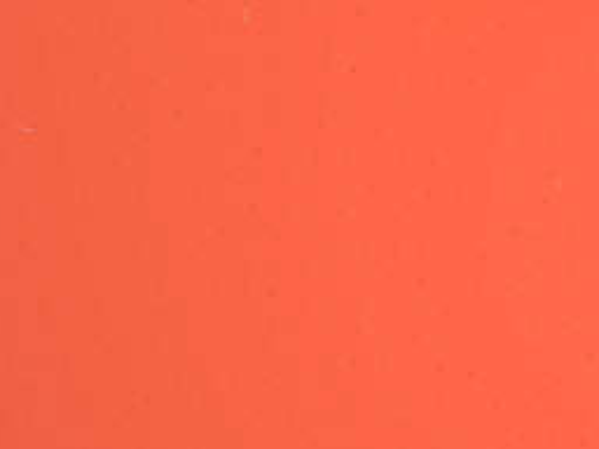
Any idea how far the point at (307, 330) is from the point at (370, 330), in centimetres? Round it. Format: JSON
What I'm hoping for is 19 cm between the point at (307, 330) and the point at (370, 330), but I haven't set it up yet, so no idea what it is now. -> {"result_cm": 2}
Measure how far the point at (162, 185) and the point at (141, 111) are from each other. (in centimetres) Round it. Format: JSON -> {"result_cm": 3}
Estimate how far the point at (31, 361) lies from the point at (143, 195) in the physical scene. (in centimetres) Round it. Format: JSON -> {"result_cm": 7}
